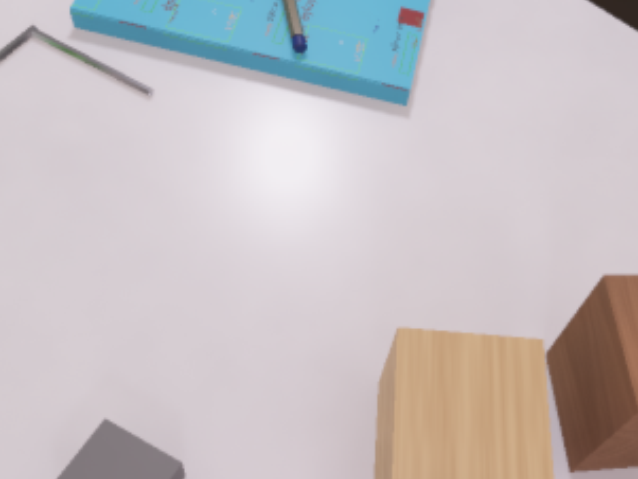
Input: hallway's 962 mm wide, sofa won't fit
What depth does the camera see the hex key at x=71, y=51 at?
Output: 479 mm
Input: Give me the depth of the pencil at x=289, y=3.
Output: 488 mm
